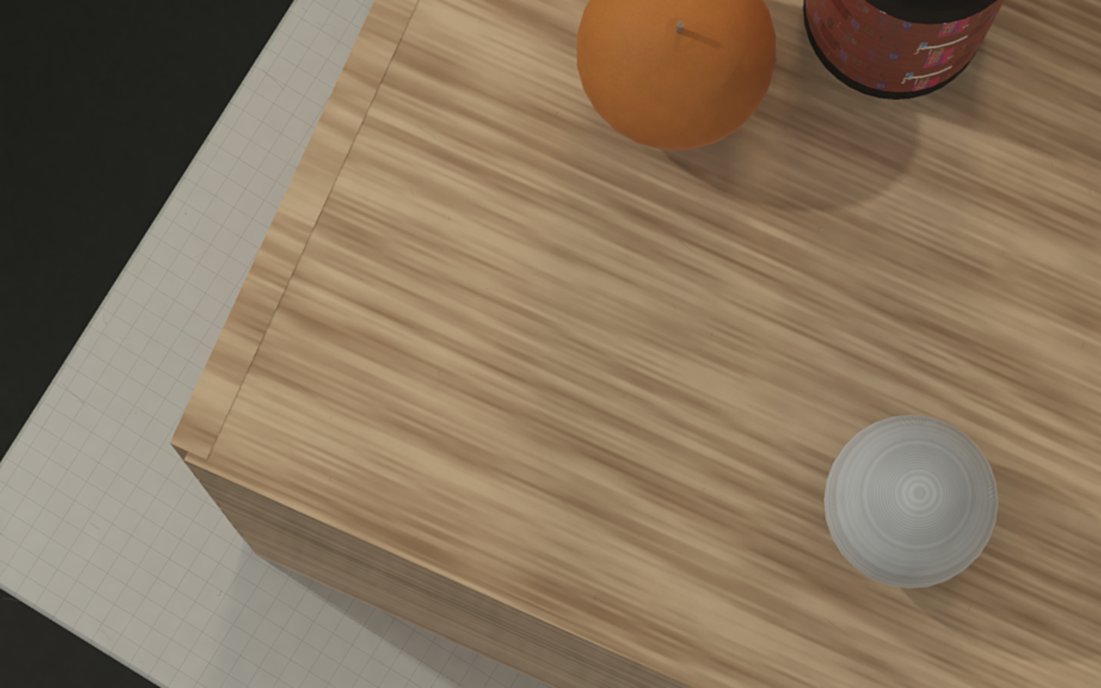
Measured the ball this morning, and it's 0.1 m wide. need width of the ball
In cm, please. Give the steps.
Real span ≈ 10.0 cm (your figure)
No estimate is needed, so the answer is 10.0 cm.
